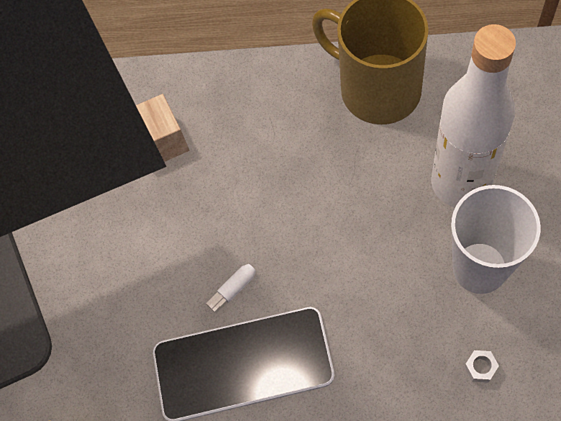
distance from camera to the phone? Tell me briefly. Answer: That's 749 millimetres.
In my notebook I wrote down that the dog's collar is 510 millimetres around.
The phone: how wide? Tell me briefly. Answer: I'd say 75 millimetres.
